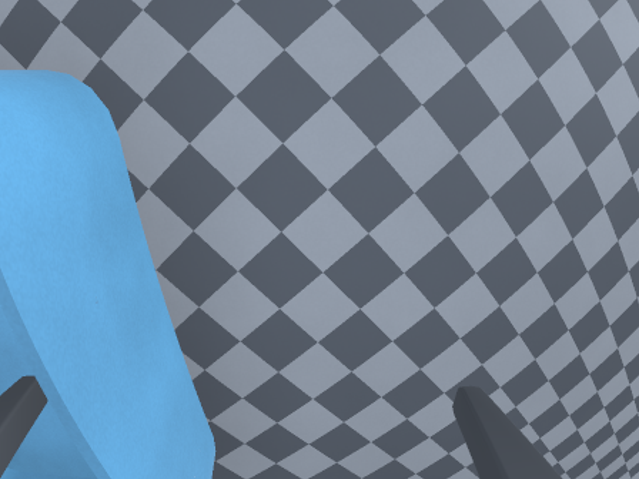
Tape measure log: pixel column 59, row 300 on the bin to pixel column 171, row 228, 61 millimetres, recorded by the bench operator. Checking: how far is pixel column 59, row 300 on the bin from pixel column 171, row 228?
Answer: 61 millimetres
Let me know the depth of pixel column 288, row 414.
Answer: 168 millimetres
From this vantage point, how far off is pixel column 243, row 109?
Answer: 123 millimetres
